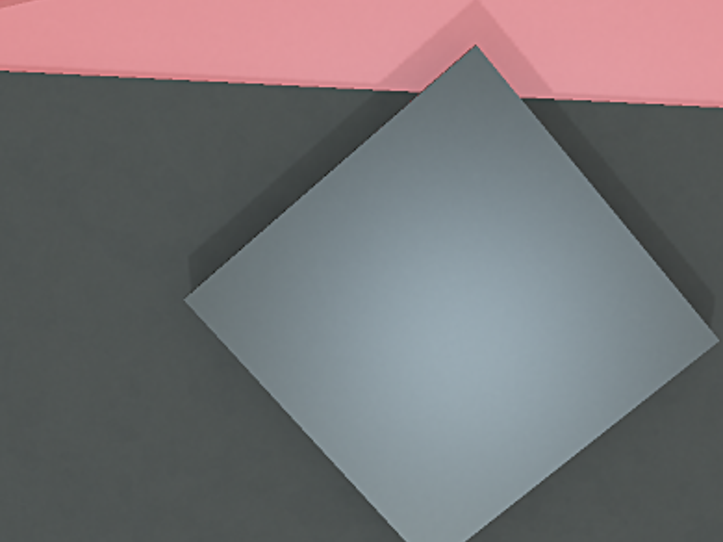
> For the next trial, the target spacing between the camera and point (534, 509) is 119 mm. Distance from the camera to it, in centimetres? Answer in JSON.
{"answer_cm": 21}
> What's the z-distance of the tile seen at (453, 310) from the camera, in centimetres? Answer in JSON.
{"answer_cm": 19.7}
